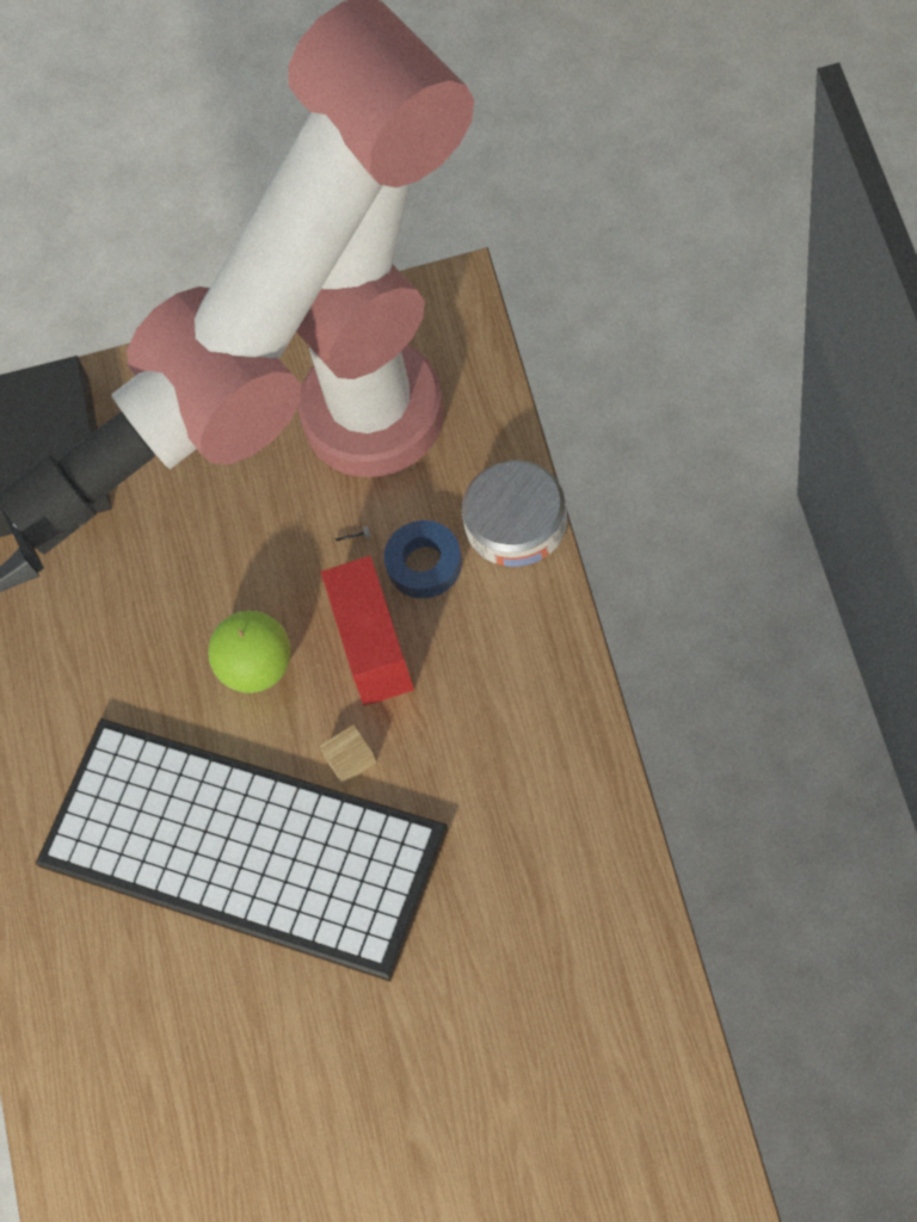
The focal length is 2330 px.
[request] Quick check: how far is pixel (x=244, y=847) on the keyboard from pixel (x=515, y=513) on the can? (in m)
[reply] 0.35
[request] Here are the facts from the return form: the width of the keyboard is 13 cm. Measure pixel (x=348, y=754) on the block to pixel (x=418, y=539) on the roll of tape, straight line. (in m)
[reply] 0.2
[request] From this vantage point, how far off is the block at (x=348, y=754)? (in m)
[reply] 1.82
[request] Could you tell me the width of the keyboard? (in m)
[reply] 0.13
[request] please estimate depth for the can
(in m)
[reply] 1.88
